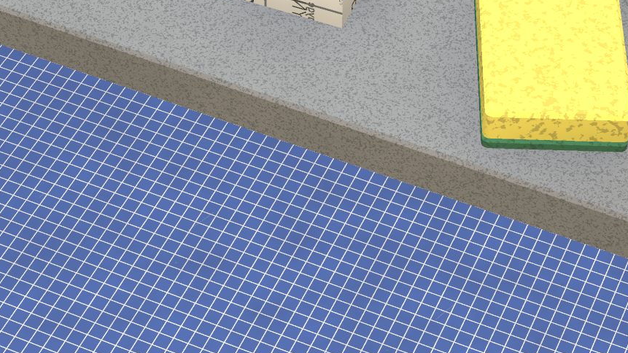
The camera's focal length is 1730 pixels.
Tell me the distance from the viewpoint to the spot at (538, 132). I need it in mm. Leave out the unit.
832
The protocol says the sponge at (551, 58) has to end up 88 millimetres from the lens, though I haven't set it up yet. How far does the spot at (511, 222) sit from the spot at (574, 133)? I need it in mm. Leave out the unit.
1141
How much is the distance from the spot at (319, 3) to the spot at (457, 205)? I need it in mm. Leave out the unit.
1111
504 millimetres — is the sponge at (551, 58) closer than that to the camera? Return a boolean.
False
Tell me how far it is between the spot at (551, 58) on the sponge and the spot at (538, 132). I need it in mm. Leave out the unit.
41
